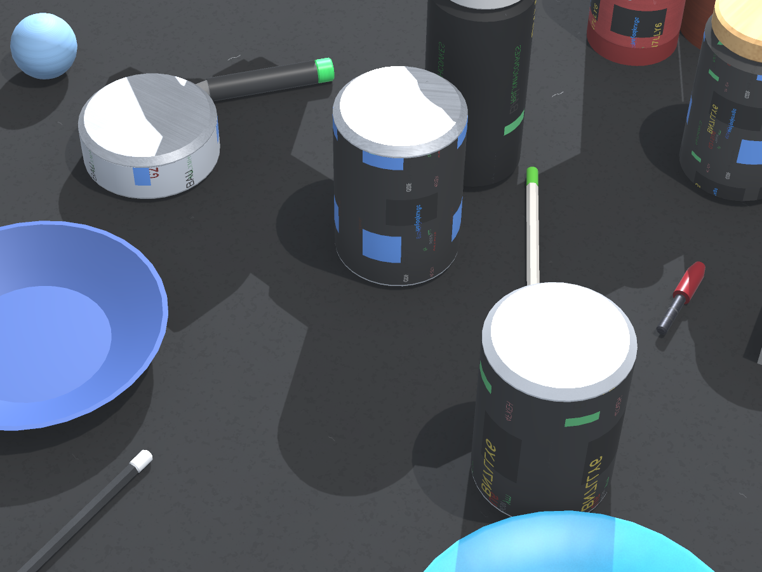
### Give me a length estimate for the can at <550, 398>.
11.6 cm

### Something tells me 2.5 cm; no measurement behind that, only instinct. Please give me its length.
11.6 cm

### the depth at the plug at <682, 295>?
89.5 cm

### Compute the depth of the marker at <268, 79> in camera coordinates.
101.3 cm

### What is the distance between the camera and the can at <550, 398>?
71.9 cm

